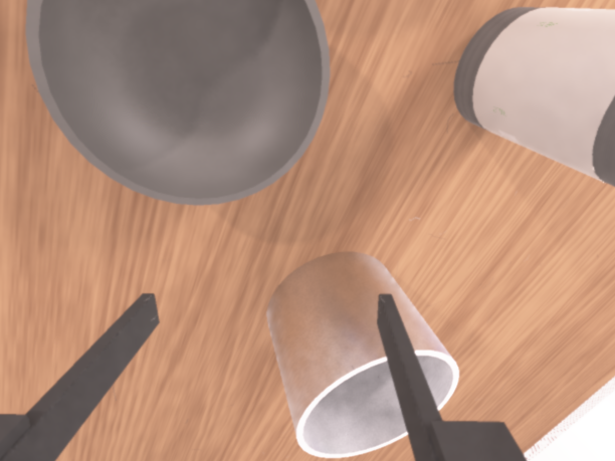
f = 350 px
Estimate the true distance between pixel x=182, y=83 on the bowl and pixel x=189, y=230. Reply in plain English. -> A straight line from pixel x=182, y=83 on the bowl to pixel x=189, y=230 would be 7.1 cm long.
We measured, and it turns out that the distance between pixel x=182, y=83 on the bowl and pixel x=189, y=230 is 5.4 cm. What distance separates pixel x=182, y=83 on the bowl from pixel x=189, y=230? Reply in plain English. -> The straight-line distance between pixel x=182, y=83 on the bowl and pixel x=189, y=230 is 5.4 cm.
